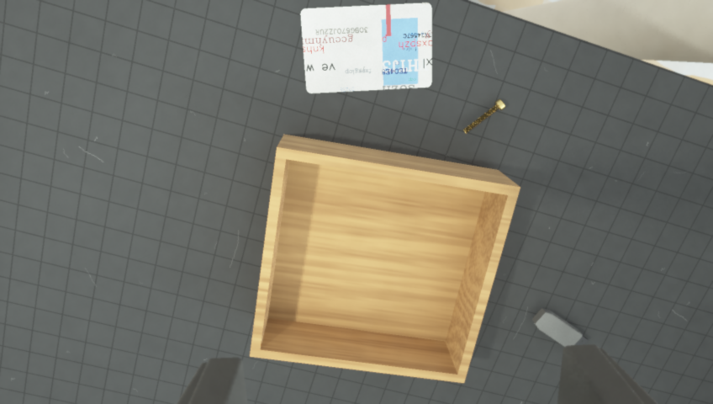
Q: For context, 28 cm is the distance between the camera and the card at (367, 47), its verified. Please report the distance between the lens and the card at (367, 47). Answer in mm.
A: 280 millimetres
